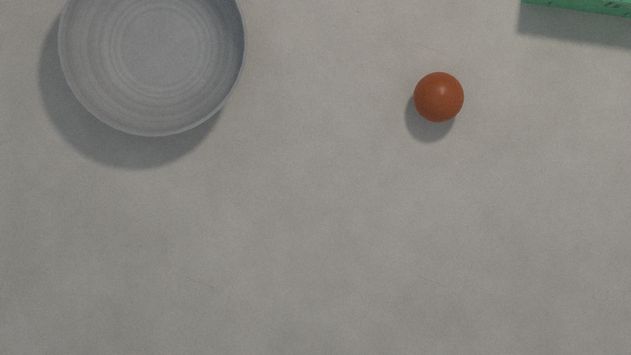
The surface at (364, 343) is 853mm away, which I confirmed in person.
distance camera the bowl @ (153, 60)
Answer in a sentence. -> The camera sees the bowl @ (153, 60) at a depth of 842mm.
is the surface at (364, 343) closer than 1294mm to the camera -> yep
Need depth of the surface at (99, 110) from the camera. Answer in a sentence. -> In camera coordinates, the surface at (99, 110) has a depth of 810mm.
